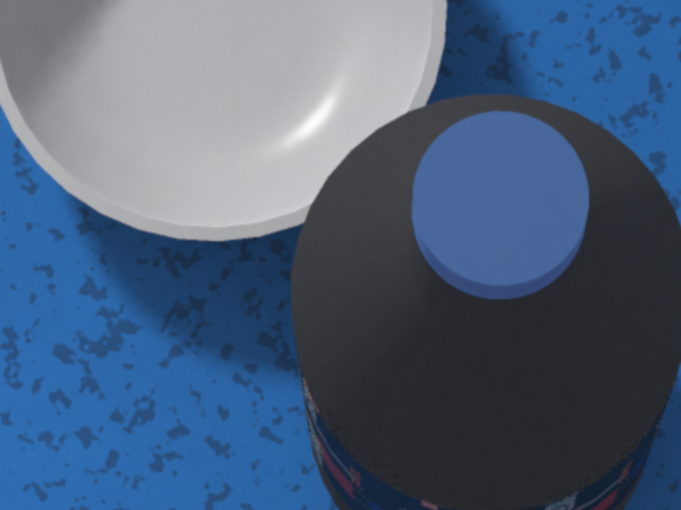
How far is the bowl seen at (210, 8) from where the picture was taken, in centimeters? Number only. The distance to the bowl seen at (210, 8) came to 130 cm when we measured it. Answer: 130
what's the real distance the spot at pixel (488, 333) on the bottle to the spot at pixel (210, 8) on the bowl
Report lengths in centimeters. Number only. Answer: 26.3
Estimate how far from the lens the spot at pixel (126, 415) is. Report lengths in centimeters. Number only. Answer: 129.1
